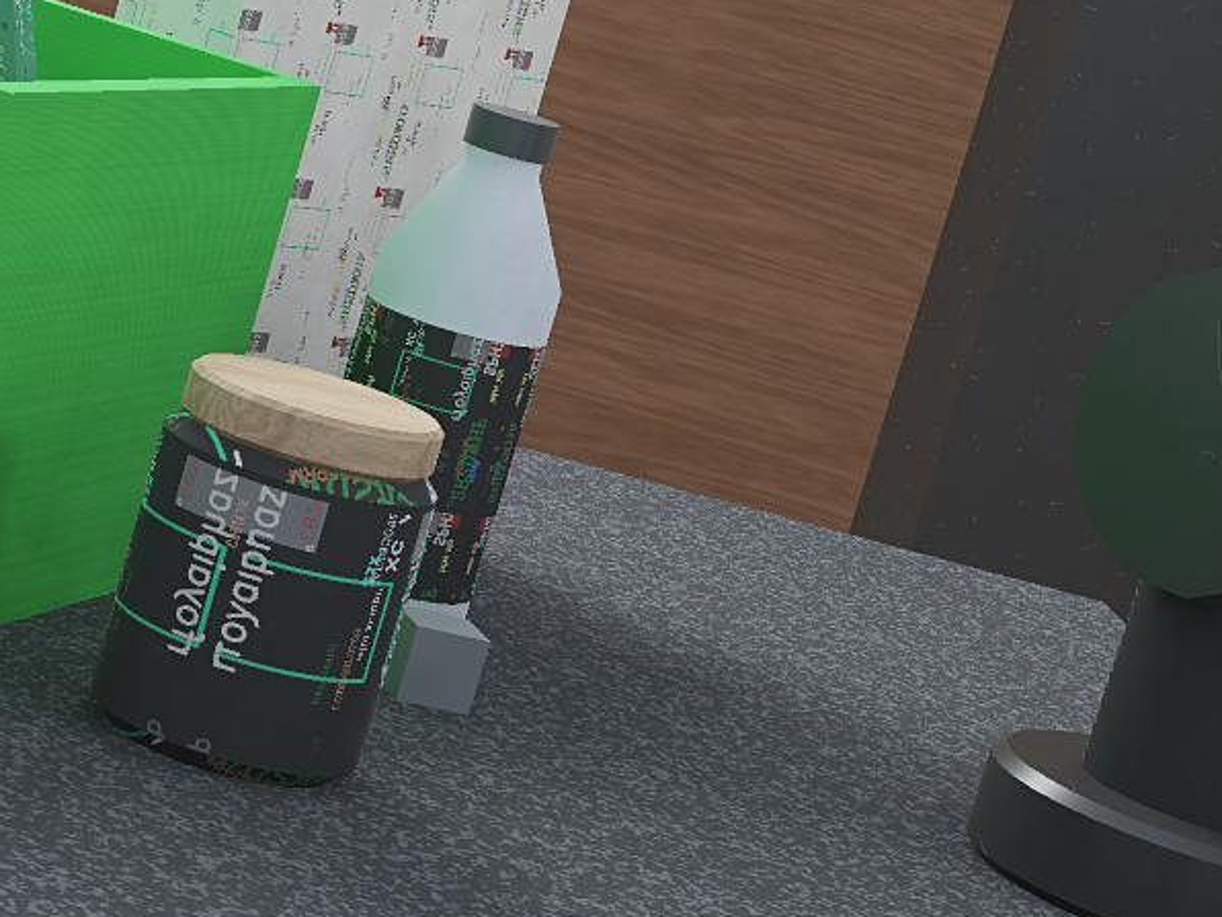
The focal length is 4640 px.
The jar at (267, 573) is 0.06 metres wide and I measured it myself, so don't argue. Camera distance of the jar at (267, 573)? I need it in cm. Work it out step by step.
Actual size ~ 6.0 cm (your figure)
Opposite edges: (132, 533), (402, 611)
Apparent size = sqrt((402 - 132)**2 + (611 - 533)**2) = 281 px
Depth = focal length * actual size / apparent size = 4640 * 6.0 / 281 = 99.1 cm
